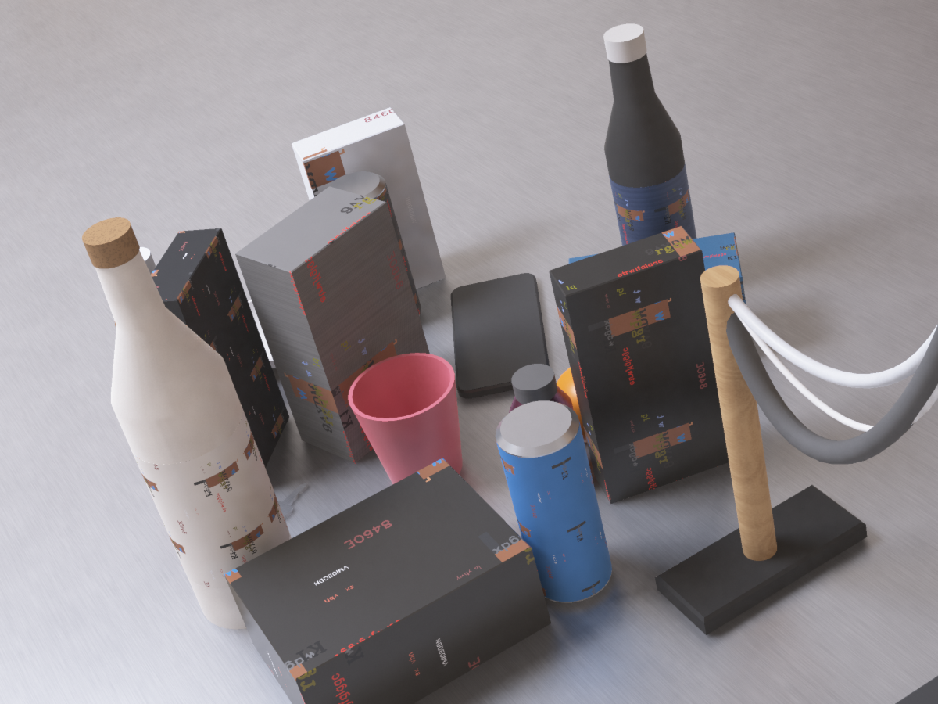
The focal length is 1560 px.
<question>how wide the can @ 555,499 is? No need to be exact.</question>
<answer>5cm</answer>
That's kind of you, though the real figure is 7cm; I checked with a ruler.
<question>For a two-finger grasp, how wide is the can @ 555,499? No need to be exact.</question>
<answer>7cm</answer>
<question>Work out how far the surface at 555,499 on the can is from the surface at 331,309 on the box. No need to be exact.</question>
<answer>35cm</answer>
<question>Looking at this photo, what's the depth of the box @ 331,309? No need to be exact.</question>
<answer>155cm</answer>
